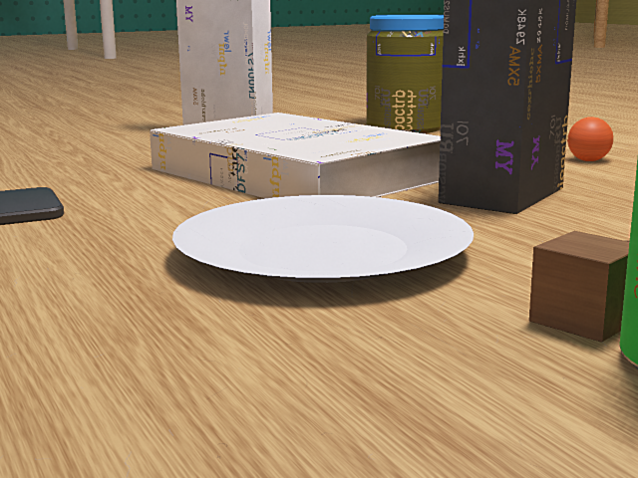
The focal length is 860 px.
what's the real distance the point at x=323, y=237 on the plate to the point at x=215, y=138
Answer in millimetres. 208 millimetres
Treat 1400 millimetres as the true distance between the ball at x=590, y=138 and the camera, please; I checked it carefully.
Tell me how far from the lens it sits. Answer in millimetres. 1400 millimetres
